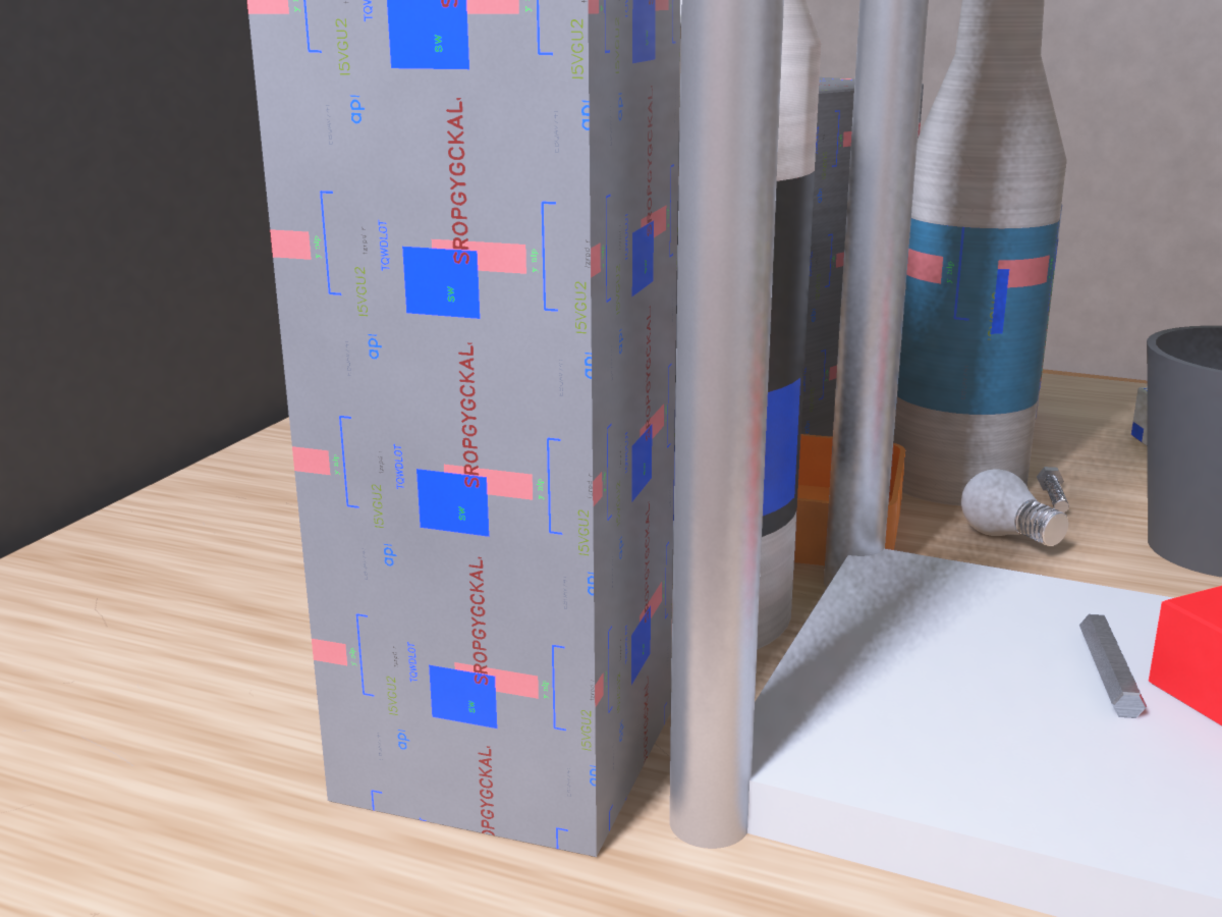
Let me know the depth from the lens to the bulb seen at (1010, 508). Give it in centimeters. About 46.9 cm
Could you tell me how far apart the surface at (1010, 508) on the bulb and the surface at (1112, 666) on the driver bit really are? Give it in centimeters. About 13 cm
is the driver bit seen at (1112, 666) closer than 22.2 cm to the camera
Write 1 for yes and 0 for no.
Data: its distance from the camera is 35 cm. 0
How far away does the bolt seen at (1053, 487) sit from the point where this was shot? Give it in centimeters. About 52.2 cm
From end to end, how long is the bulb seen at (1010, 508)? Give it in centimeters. About 3.9 cm
